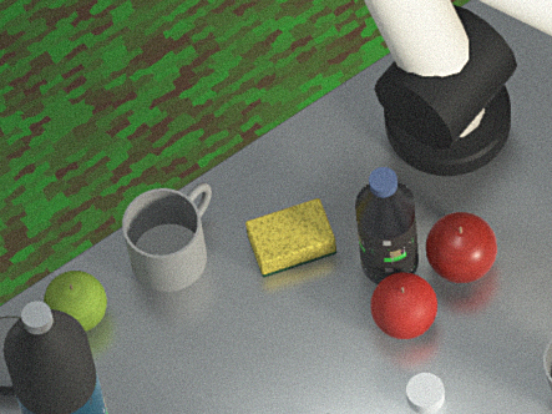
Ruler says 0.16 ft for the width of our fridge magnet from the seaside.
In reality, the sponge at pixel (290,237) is 0.3 ft wide.
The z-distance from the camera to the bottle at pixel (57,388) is 12.1 ft.
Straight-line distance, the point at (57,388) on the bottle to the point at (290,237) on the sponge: 1.3 ft.
